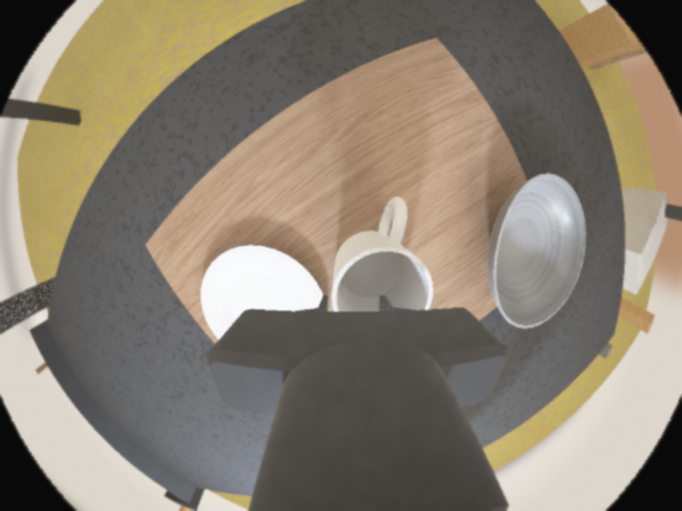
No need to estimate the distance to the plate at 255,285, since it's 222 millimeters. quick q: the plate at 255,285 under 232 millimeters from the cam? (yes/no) Yes
